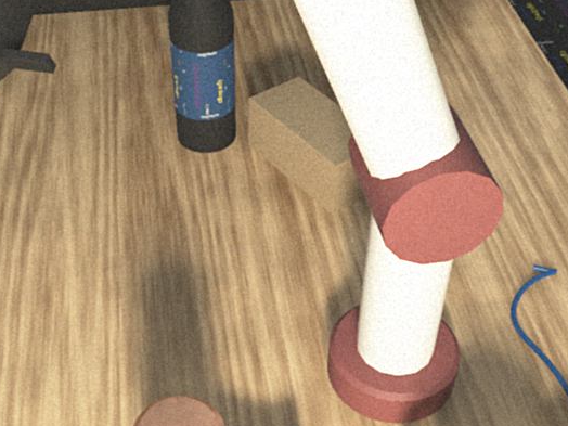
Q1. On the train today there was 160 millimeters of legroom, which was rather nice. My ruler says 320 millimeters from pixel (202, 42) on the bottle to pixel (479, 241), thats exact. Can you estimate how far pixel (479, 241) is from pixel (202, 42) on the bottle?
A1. 320 millimeters

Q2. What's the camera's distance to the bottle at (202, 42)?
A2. 721 millimeters

